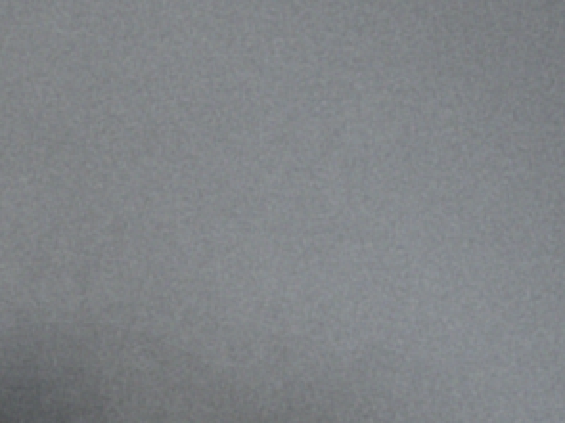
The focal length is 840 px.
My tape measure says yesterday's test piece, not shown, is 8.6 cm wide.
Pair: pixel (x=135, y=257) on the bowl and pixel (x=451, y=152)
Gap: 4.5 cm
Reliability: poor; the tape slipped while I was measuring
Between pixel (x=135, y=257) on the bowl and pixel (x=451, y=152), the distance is 5 cm.
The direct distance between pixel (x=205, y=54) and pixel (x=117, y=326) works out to 4.1 cm.
